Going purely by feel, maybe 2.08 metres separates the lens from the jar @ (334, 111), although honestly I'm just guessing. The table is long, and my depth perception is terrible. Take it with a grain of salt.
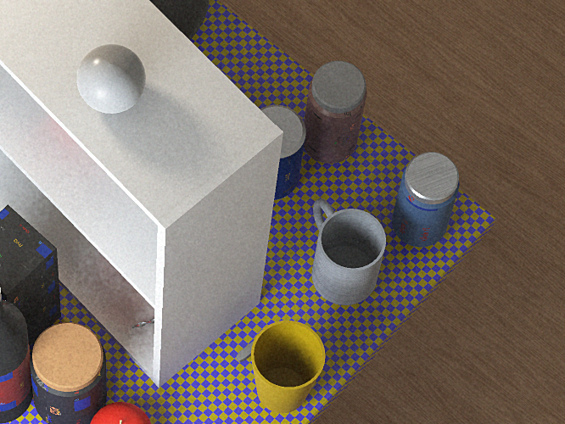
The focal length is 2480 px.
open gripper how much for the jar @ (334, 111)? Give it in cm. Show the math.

Distance ≈ 277.6 cm
Edges: (306, 107), (362, 116)
Apparent size = √((362 - 306)² + (116 - 107)²) = 57 px
Physical size = distance · apparent size / focal length = 277.6 · 57 / 2480 = 6.4 cm
